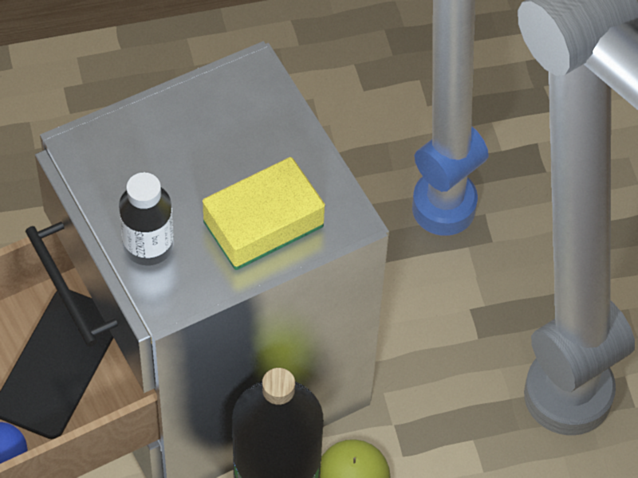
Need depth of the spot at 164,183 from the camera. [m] 2.05
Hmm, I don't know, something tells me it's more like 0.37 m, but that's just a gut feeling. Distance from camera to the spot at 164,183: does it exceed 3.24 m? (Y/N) N
